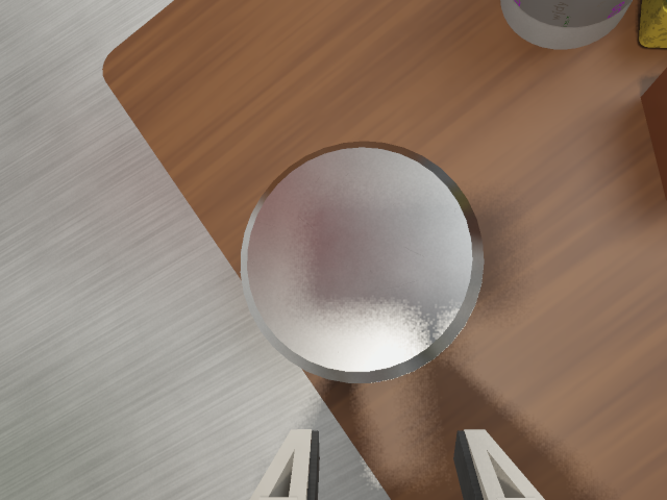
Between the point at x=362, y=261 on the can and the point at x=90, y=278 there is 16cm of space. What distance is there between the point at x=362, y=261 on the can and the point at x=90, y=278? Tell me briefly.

Using the given value, 16cm.

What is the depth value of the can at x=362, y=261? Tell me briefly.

The camera is 20cm from the can at x=362, y=261.

